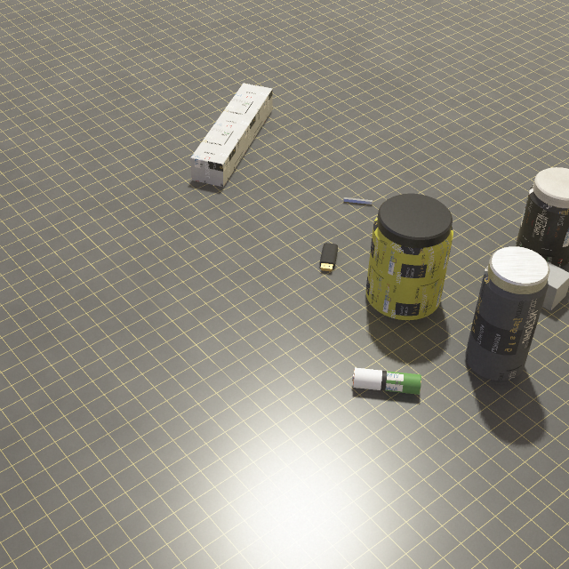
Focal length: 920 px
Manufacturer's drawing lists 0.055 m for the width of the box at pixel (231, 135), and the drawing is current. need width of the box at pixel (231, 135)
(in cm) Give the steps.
Real span = 5.5 cm (from the question)
No estimate is needed, so the answer is 5.5 cm.
